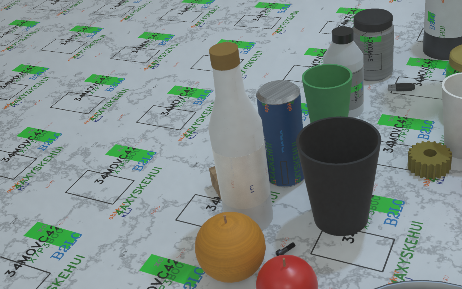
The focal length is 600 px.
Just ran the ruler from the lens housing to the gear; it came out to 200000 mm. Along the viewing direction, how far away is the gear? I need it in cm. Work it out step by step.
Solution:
200000 mm can't be right, so I'll go by the picture.
Actual size ≈ 5.2 cm
Edges: (407, 159), (451, 161)
Size in the image = √((451 - 407)² + (161 - 159)²) = 44 px
Depth = focal length · actual size / size in the image = 600 · 5.2 / 44 = 70.9 cm
